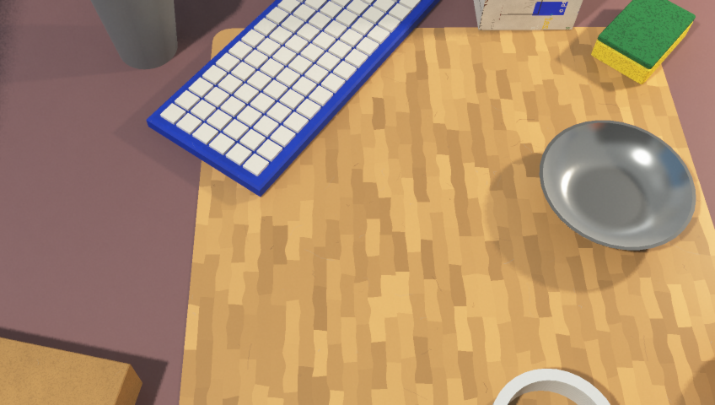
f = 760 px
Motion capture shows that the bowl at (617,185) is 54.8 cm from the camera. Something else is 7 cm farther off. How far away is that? 61.8 cm.
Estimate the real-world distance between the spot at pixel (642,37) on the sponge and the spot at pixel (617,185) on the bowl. 13.3 cm.
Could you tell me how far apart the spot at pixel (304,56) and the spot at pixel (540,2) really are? 19.3 cm.
